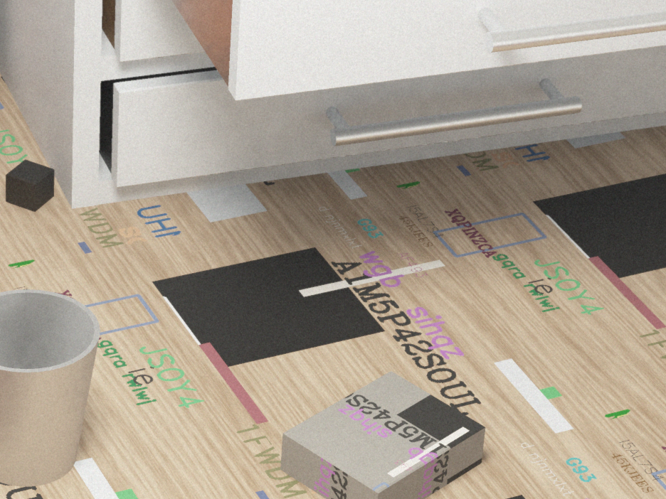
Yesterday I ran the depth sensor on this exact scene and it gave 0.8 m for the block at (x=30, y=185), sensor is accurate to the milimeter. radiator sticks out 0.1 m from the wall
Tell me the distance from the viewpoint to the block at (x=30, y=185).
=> 0.8 m.
